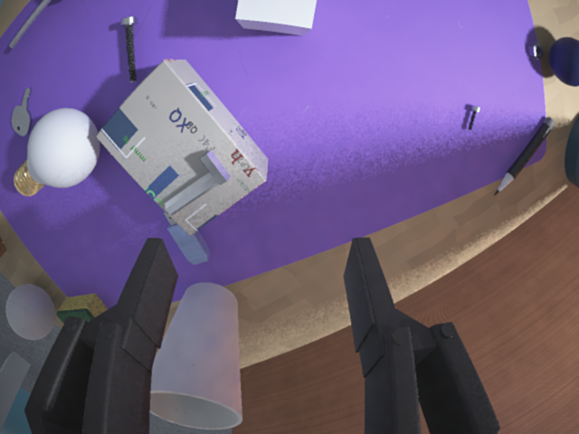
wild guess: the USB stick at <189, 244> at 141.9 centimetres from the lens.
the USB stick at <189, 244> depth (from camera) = 20.9 centimetres
